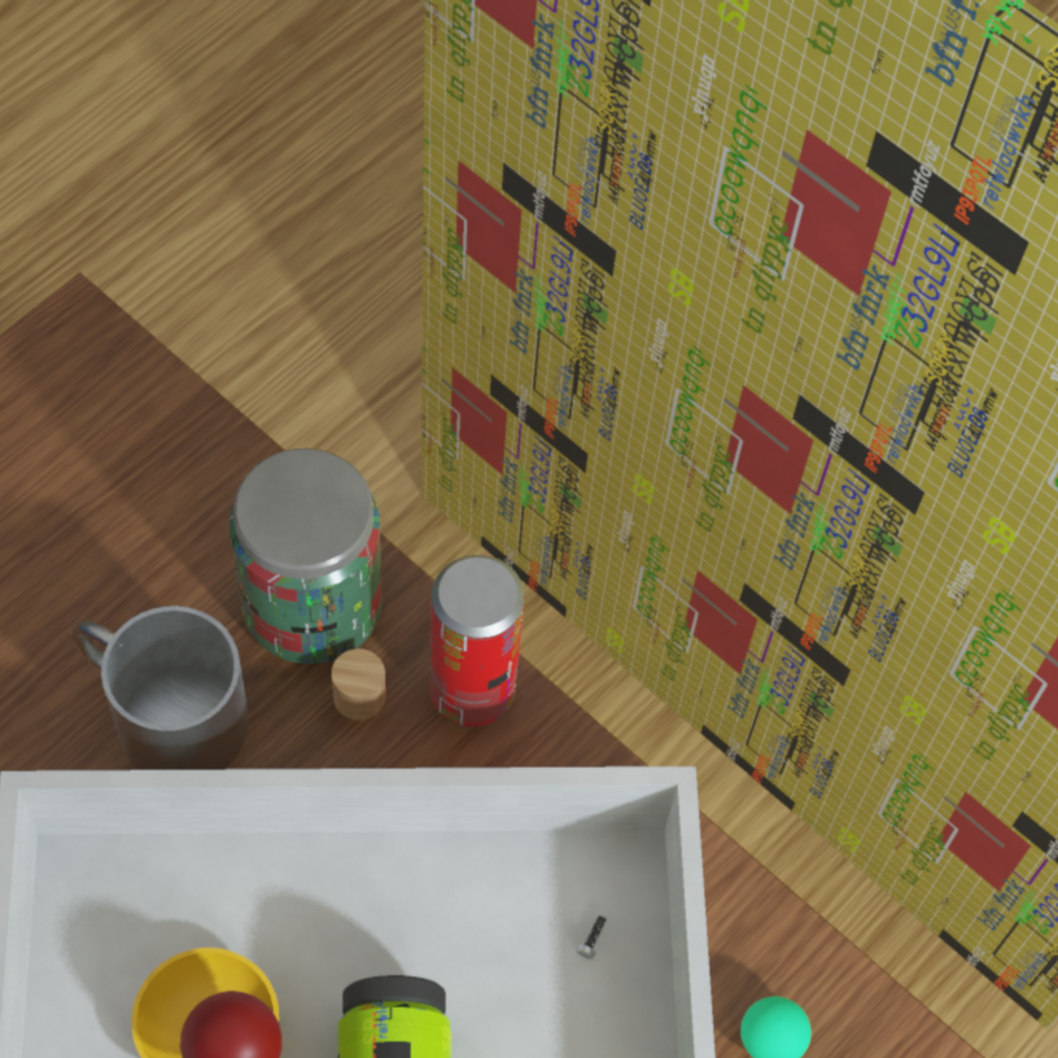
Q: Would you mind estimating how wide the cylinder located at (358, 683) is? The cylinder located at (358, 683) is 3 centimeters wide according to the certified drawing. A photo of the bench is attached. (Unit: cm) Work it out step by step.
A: Physical size ≈ 3.0 cm, as given
So the width is 3.0 cm.
